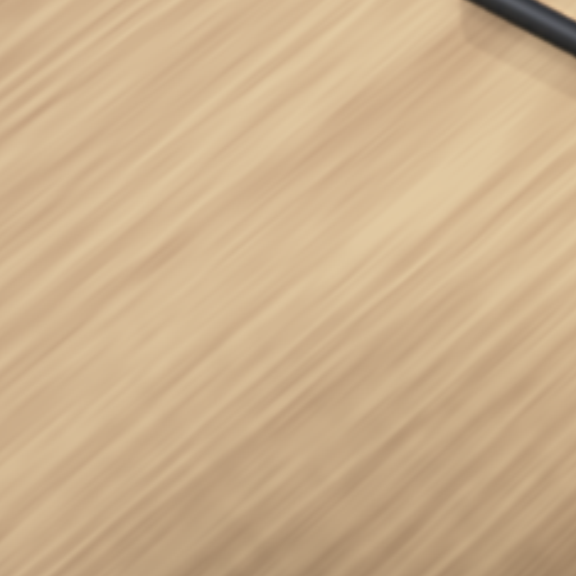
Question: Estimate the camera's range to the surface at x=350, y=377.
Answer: ~8.6 inches

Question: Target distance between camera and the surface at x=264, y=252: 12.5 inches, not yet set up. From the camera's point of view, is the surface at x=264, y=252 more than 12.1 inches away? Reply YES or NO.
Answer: NO

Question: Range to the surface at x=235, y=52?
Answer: ~8.9 inches

